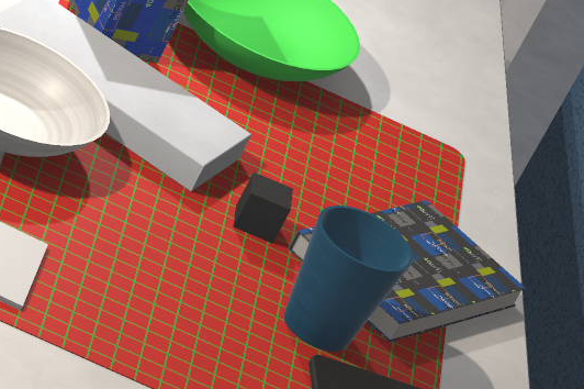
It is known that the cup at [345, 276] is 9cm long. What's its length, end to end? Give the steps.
Actual size ≈ 9.0 cm (your figure)
No estimate is needed, so the answer is 9.0 cm.
